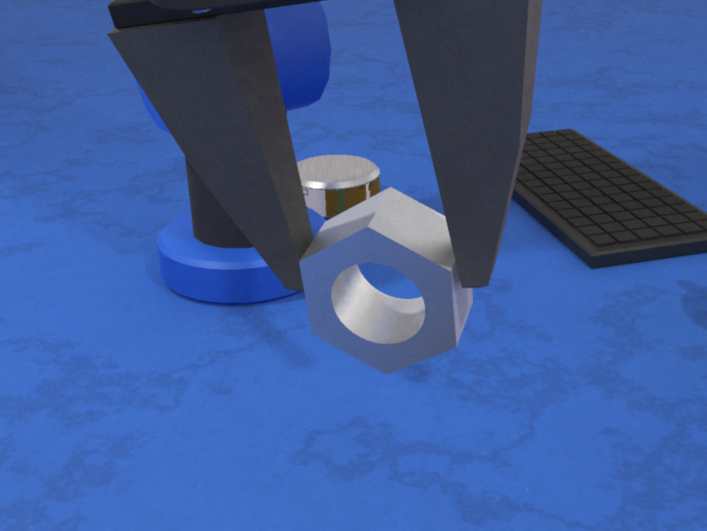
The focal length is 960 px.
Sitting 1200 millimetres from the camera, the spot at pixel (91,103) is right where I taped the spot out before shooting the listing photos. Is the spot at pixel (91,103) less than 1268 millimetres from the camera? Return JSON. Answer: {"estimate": true}
